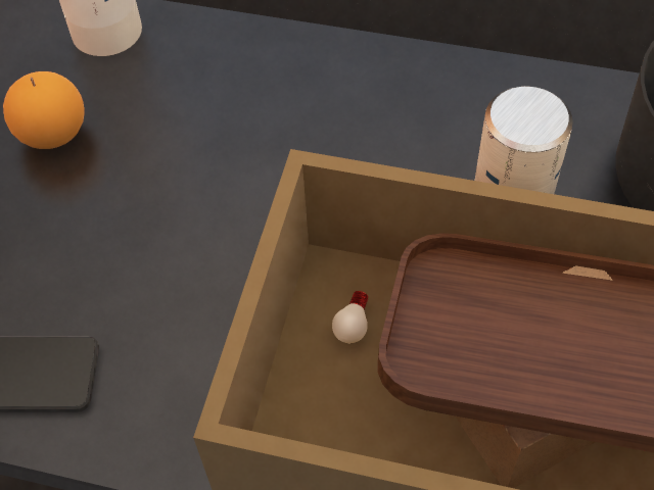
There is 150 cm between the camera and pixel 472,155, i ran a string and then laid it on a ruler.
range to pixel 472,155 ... 150 cm
